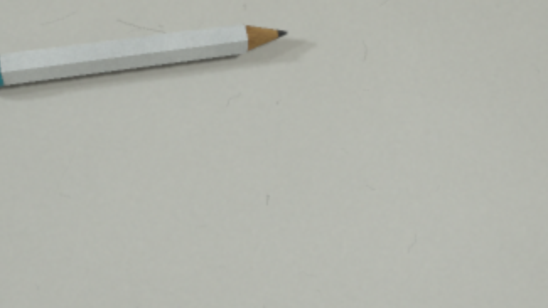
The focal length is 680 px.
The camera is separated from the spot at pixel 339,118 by 244 mm.
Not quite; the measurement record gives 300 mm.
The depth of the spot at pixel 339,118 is 300 mm.
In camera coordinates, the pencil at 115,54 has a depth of 273 mm.
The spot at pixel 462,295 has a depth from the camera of 293 mm.
